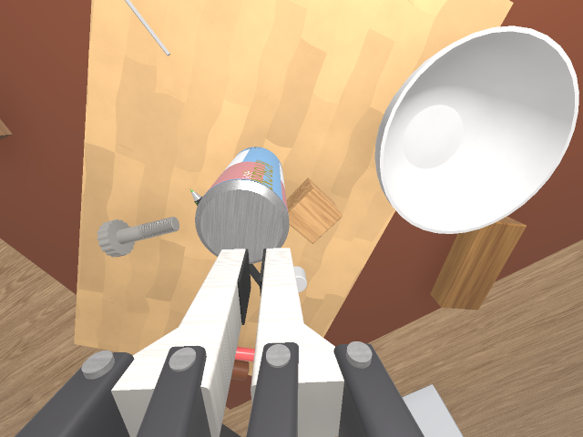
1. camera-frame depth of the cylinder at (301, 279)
About 29.3 centimetres.
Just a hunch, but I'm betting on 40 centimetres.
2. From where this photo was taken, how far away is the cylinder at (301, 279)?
About 29.3 centimetres.
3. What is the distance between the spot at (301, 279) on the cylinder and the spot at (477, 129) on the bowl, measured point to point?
About 24.2 centimetres.
